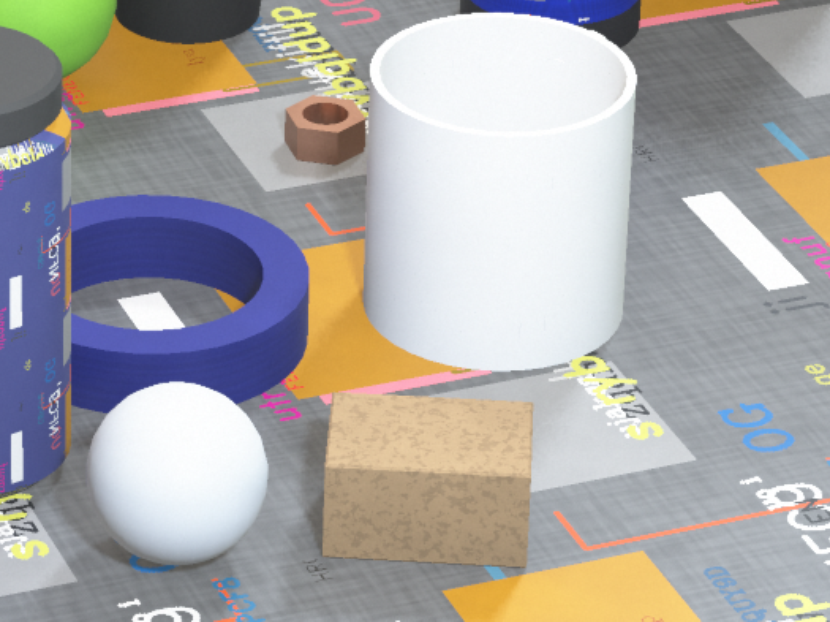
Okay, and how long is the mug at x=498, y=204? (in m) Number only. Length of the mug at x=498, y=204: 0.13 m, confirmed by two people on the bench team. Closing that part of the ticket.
0.13
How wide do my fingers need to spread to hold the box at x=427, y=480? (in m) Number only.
0.07
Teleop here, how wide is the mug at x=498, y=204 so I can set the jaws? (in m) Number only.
0.09
